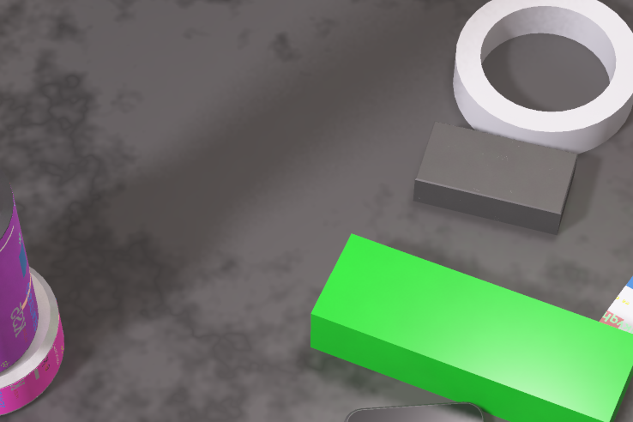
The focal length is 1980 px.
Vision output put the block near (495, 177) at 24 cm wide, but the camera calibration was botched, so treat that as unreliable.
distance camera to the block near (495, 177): 108 cm.
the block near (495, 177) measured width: 5 cm.
